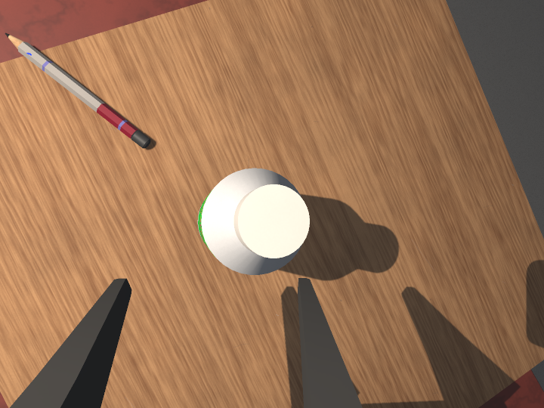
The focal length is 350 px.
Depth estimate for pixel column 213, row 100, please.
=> 10.5 in
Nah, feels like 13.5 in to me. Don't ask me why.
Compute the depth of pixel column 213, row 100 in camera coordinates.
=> 10.5 in
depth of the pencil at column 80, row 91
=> 9.3 in
